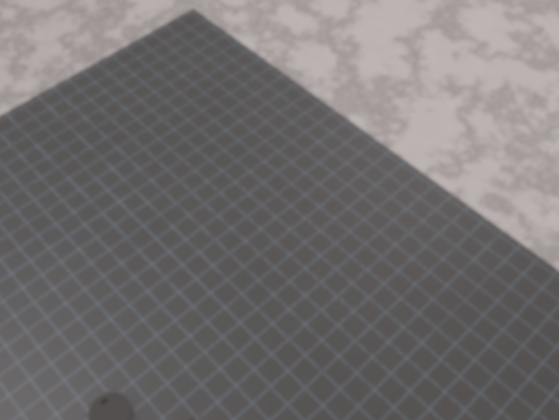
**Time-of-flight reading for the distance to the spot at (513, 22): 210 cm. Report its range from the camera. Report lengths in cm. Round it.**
210 cm.

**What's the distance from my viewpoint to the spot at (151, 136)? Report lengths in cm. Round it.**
The depth is 56 cm.

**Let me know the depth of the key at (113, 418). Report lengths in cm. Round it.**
The depth is 42 cm.

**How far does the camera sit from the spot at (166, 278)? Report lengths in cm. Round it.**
48 cm from the camera.

